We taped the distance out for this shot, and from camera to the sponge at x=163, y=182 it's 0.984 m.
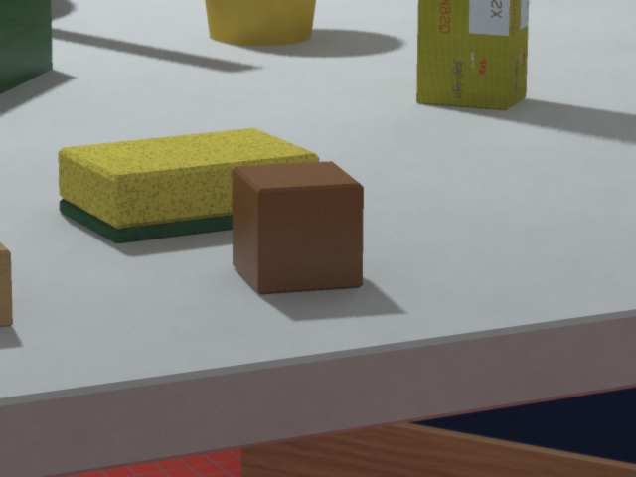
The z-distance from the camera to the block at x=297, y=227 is 0.907 m.
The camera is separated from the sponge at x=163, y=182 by 0.984 m.
